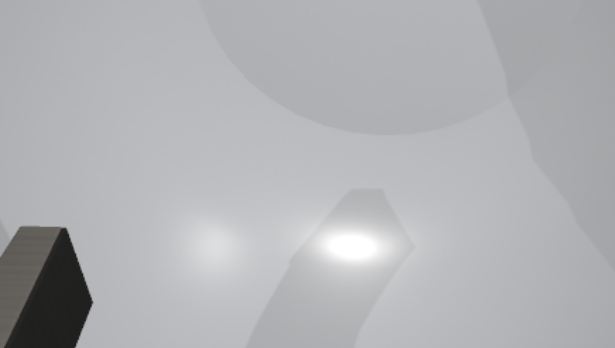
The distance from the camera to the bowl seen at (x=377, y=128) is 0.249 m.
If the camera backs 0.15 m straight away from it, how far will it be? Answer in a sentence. It works out to 0.399 m.
